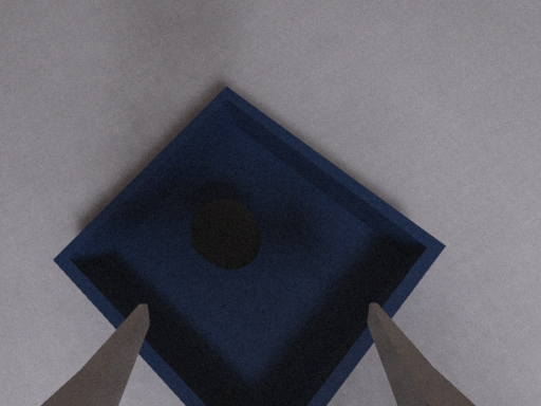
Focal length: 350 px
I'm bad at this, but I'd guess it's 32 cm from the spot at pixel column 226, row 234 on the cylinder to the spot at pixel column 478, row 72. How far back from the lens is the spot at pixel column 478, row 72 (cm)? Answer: ~27 cm
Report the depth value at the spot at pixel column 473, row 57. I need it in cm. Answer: ~28 cm
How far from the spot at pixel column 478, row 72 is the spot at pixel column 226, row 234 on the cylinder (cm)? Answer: ~23 cm
